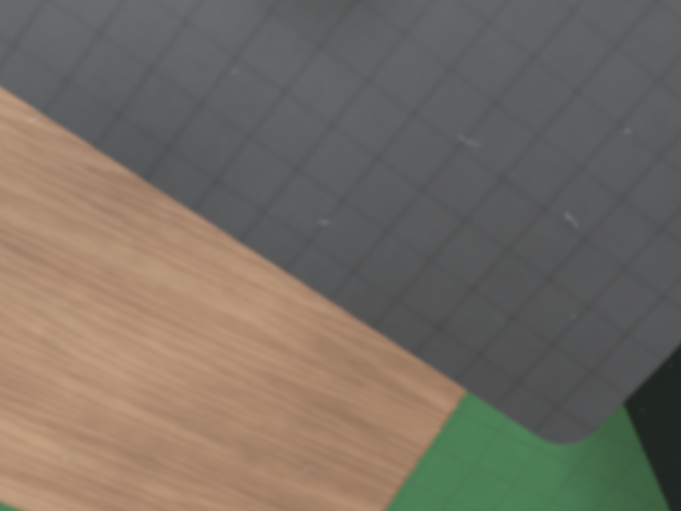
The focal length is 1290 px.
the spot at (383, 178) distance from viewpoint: 52.3cm
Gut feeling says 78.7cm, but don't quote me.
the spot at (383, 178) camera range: 52.3cm
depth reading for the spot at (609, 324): 55.7cm
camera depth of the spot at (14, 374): 55.7cm
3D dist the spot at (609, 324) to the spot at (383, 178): 12.2cm
